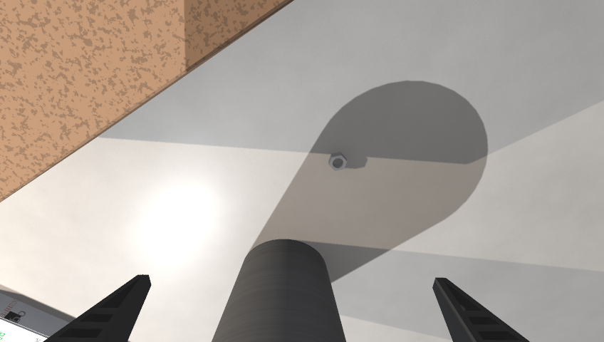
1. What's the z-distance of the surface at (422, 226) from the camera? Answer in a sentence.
I'd say 22.2 cm.
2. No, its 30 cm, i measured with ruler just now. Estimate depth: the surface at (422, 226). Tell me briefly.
30 cm, going by the figure you gave.
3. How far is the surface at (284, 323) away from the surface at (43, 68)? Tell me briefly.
Straight line: 19 cm.
